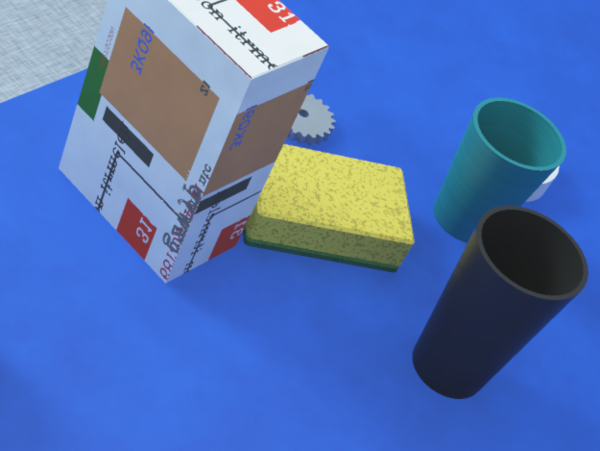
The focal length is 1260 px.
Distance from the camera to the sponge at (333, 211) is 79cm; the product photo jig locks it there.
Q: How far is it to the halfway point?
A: 39.5cm
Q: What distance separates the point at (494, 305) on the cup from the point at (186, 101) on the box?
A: 20.1cm
